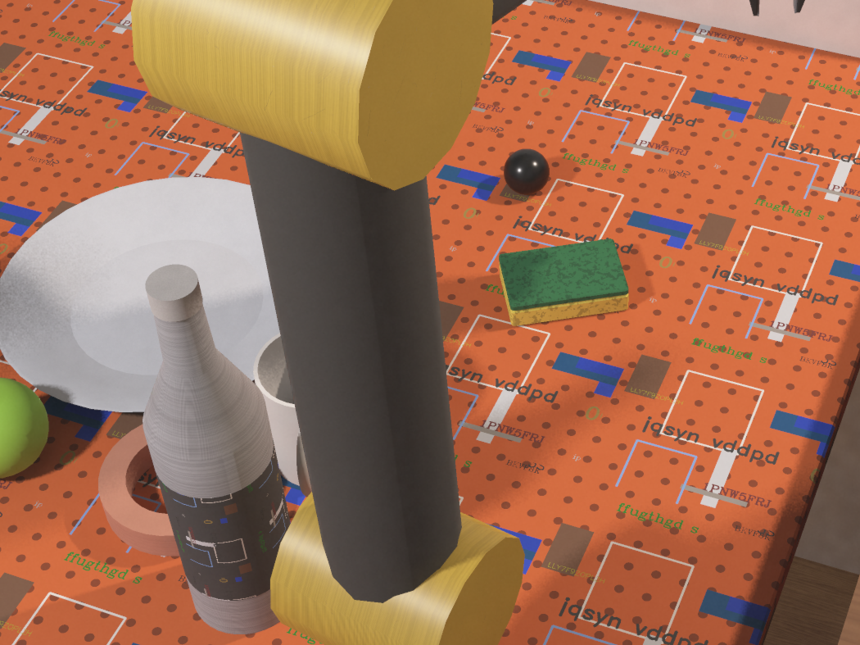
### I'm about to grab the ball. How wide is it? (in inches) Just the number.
1.5

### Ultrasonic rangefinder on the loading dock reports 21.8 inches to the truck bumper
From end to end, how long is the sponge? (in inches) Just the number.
3.9

